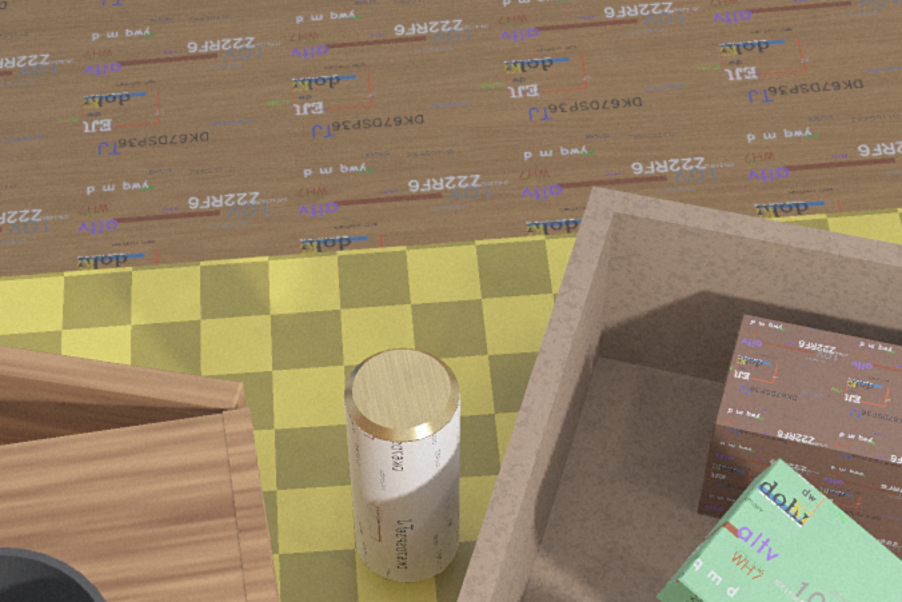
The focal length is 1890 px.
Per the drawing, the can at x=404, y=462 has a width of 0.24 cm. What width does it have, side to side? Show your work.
0.24 cm can't be right, so I'll go by the picture.
Depth ≈ 88.9 cm
Edge pixels: (350, 465), (459, 465)
Span in the image = 459 - 350 = 109 px
Actual span = depth * span in the image / focal length = 88.9 * 109 / 1890 = 5.1 cm
